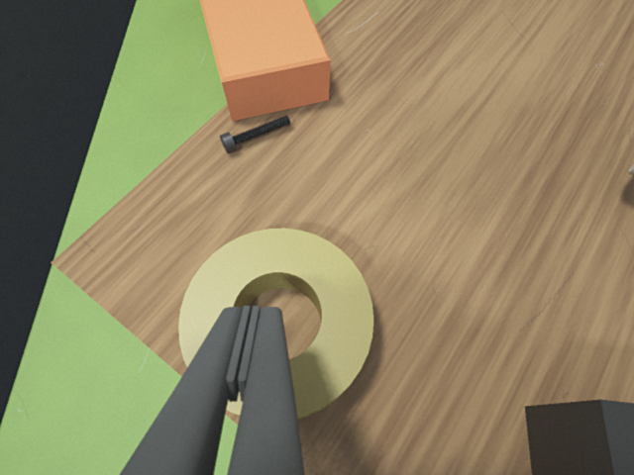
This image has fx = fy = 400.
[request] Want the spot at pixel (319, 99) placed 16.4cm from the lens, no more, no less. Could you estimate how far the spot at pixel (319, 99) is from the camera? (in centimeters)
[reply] 20.4cm
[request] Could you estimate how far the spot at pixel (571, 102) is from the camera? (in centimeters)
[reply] 20.9cm
